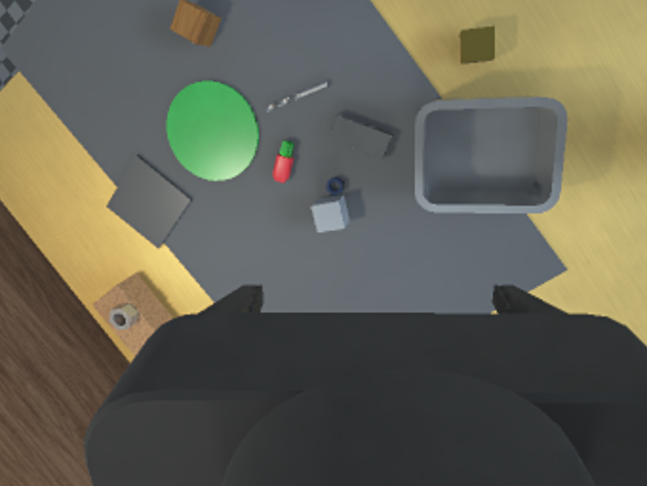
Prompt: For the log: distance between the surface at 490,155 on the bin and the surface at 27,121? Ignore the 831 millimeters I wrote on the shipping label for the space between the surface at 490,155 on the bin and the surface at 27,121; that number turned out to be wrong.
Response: 514 millimeters.

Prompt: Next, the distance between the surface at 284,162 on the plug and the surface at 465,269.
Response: 214 millimeters.

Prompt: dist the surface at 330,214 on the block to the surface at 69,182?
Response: 325 millimeters.

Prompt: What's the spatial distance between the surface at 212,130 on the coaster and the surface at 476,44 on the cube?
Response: 270 millimeters.

